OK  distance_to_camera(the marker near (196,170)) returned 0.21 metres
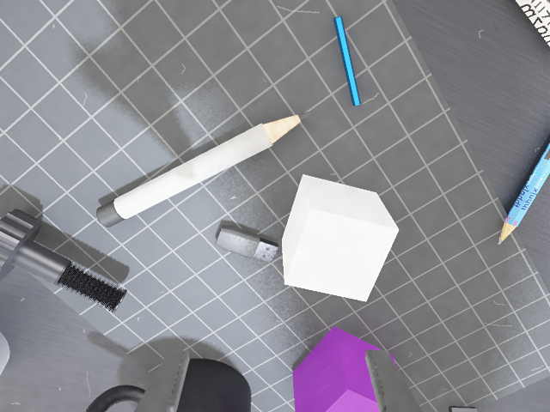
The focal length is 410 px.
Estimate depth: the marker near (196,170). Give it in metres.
You said it's 0.21 metres.
